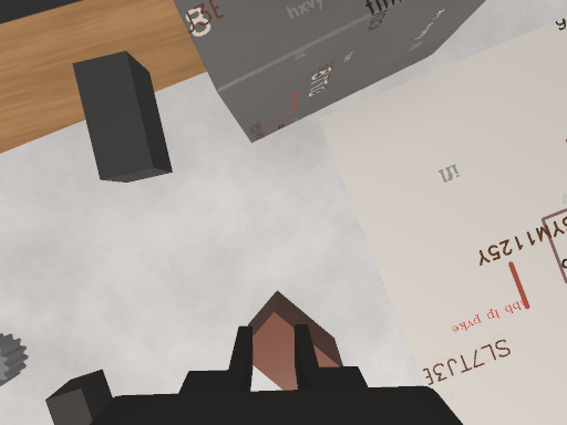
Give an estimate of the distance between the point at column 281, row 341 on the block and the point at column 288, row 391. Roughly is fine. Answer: roughly 10 cm
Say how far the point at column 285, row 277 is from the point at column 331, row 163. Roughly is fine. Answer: They're about 8 cm apart.
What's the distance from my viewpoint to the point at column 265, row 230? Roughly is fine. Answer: Its depth is about 21 cm.
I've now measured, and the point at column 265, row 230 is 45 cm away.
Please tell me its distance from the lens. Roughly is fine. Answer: Depth: 45 cm.
